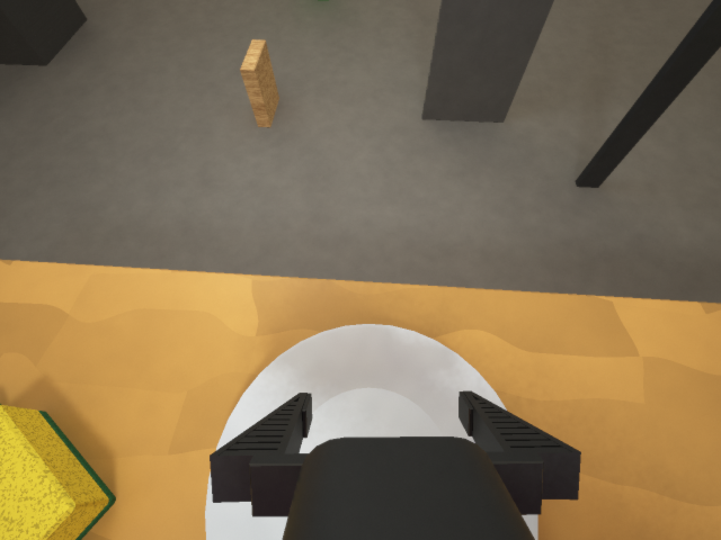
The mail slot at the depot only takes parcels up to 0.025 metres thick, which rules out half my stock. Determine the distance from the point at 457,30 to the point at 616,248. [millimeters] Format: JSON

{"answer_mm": 971}

